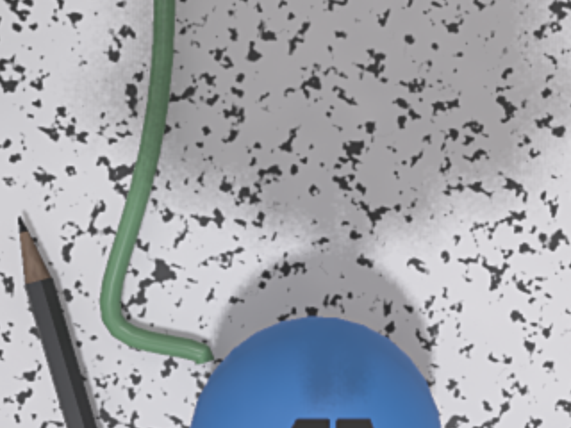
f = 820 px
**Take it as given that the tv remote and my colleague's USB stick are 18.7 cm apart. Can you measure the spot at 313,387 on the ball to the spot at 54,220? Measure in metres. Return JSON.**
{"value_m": 0.106}

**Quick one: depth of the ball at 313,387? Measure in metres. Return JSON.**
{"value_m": 0.191}

